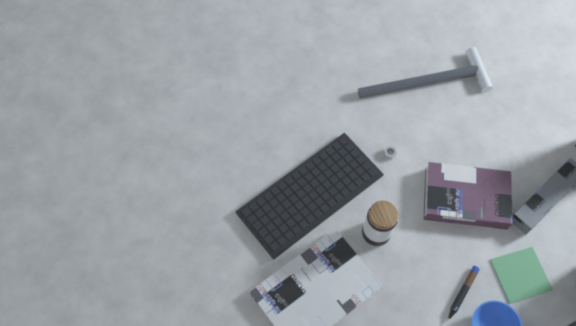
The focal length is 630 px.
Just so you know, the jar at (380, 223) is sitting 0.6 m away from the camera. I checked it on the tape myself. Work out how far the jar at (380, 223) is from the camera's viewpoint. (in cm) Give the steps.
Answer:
Distance = 60.0 cm (given)
No estimate is needed, so the answer is 60.0 cm.
